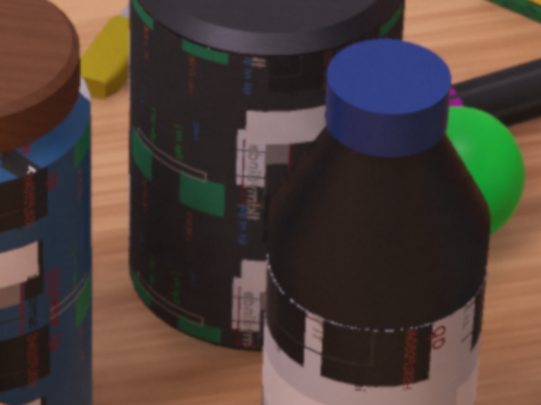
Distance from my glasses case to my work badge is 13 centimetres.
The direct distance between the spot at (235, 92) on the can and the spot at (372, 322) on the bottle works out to 9 centimetres.
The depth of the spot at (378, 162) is 81.8 centimetres.
